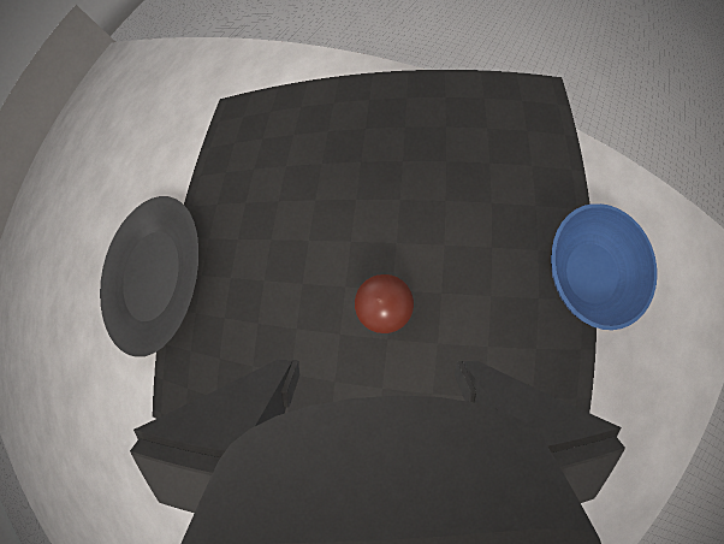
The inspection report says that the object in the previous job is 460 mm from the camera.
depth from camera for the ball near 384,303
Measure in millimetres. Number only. 215
